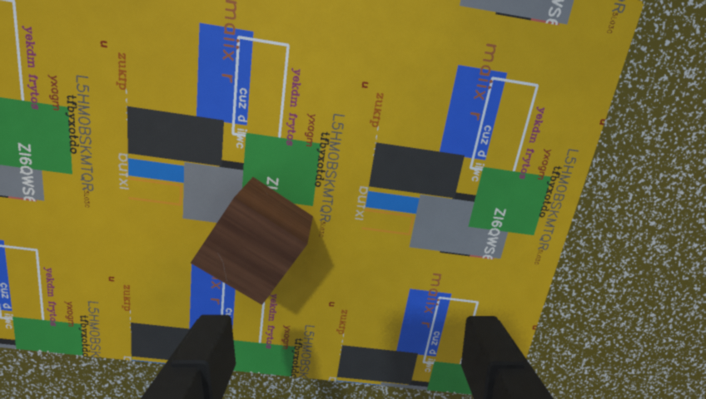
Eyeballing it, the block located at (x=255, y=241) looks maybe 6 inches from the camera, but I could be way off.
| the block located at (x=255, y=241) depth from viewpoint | 5 inches |
